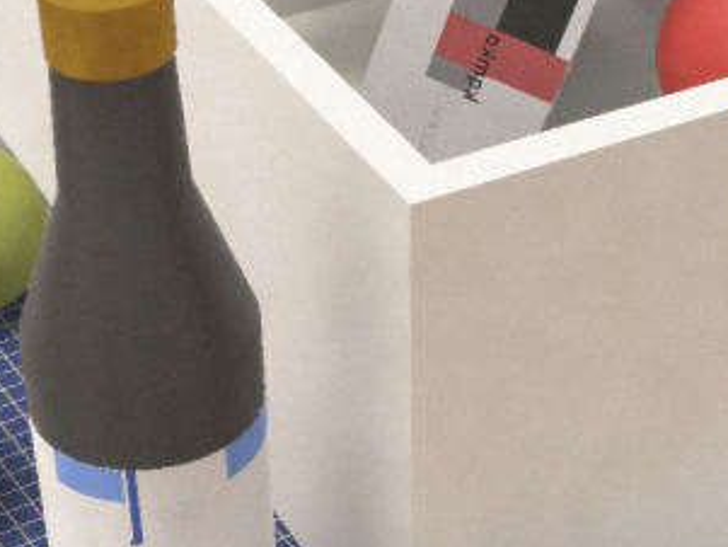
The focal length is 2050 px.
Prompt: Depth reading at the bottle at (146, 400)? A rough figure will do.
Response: About 48 cm.

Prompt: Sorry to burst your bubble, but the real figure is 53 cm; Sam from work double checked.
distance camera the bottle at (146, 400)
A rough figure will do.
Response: 53 cm.

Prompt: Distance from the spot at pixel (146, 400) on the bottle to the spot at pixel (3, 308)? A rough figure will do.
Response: About 30 cm.

